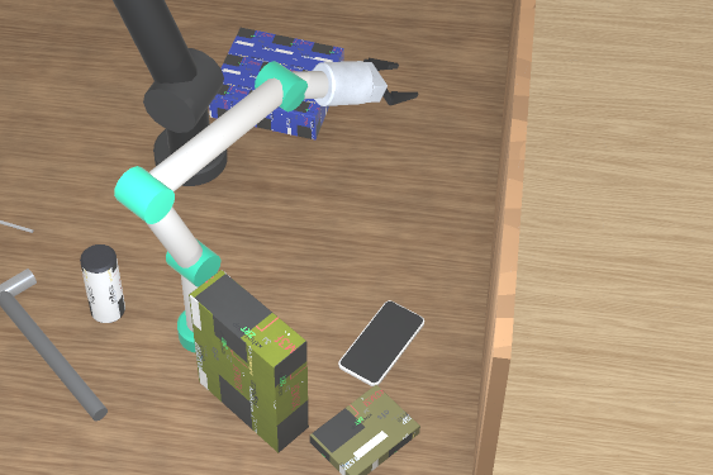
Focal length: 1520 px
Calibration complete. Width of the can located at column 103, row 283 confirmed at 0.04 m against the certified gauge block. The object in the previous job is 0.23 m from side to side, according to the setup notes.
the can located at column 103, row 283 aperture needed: 0.04 m
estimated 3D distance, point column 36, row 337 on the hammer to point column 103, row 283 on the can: 0.11 m
